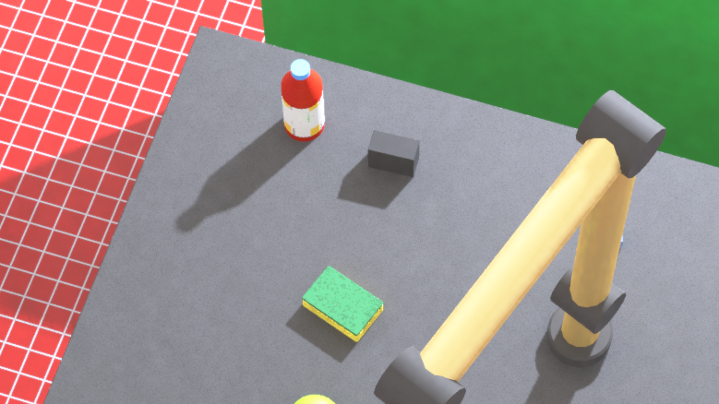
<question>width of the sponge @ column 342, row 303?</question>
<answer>0.08m</answer>
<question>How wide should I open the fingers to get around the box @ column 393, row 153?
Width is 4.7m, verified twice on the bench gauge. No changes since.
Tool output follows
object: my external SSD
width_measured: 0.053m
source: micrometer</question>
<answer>About 0.08m, going by the photo. Is 4.7m a typo?</answer>
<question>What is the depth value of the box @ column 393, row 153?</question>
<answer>3.17m</answer>
